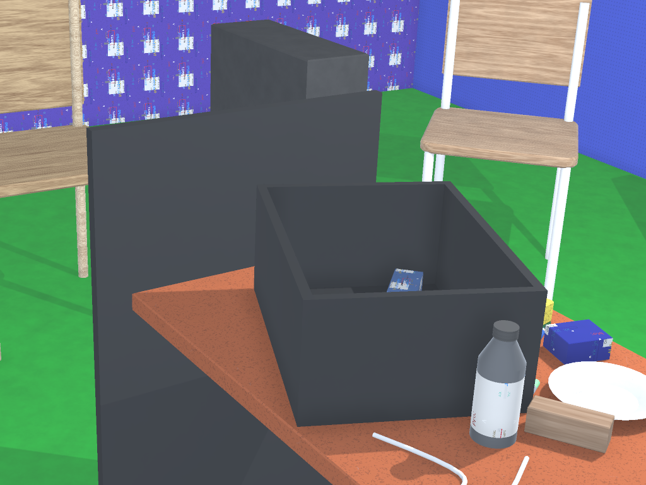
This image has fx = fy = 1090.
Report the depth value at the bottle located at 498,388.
~1.27 m
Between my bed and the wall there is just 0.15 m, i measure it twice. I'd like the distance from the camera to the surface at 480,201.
~4 m
